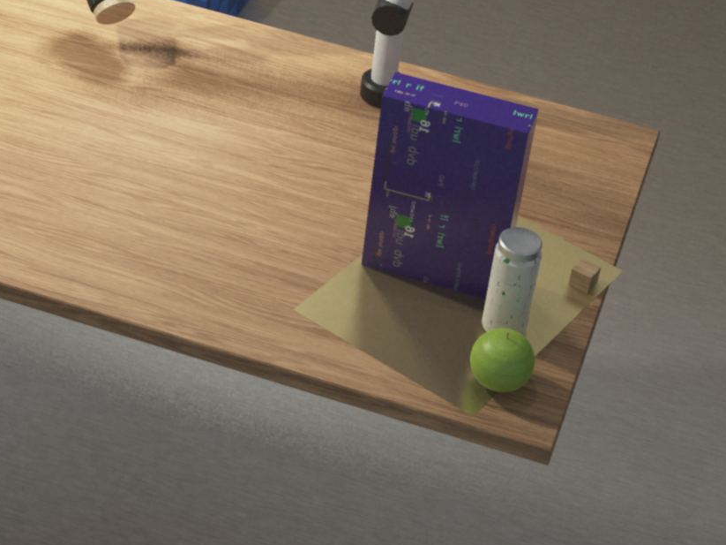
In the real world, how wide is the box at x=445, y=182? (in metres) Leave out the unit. 0.2
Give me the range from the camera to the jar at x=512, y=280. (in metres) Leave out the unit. 2.25
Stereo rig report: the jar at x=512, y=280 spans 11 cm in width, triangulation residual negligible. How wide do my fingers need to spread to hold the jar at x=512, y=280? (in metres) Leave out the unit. 0.11
